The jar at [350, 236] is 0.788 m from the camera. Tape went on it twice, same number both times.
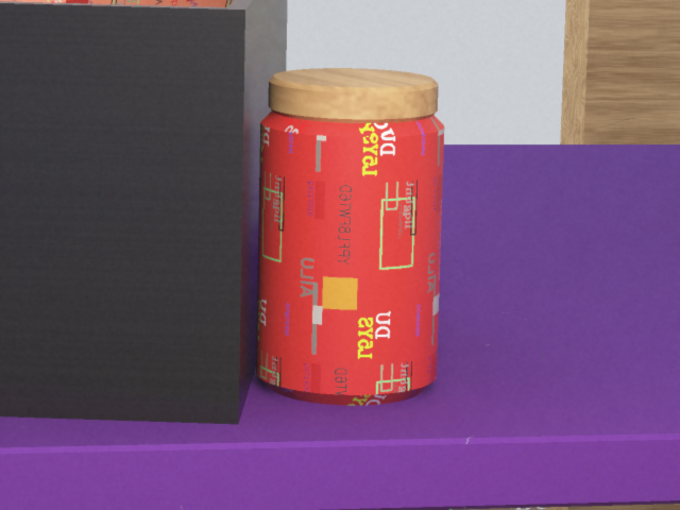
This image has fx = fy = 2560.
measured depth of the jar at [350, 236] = 0.788 m
